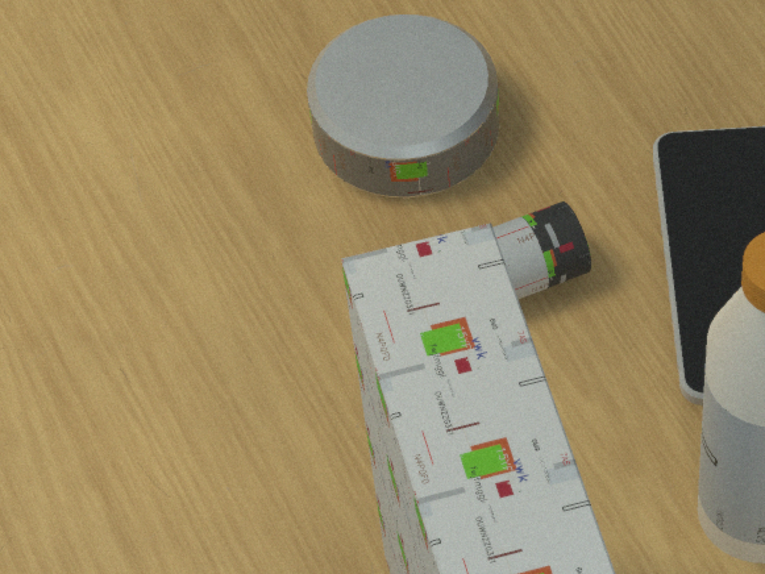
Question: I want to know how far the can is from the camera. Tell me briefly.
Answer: The depth is 43.9 in.

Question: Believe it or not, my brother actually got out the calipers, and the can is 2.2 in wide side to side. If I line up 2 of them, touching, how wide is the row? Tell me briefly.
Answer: It works out to 4.4 in.

